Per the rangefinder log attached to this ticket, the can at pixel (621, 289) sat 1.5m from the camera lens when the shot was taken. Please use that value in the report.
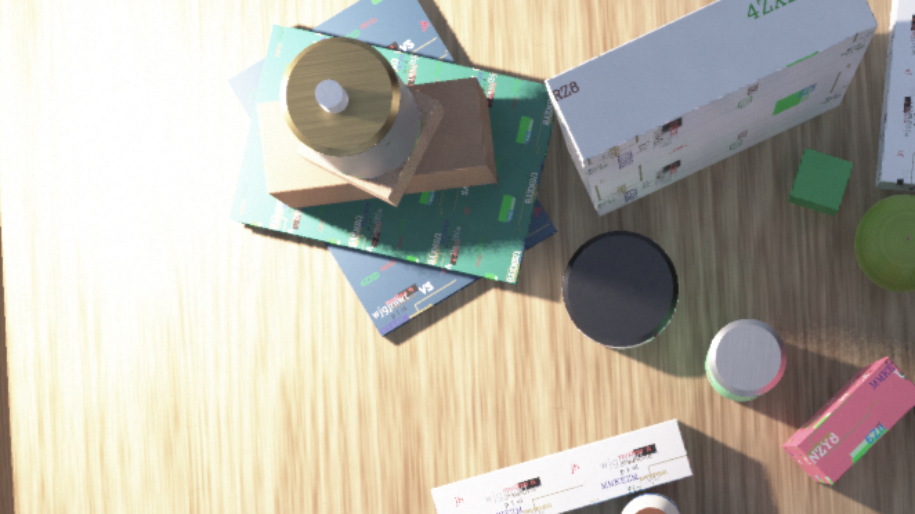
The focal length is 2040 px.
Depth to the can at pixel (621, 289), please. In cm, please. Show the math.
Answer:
Depth = 150.0 cm (as stated)
There's nothing to calculate: the depth is 150.0 cm.
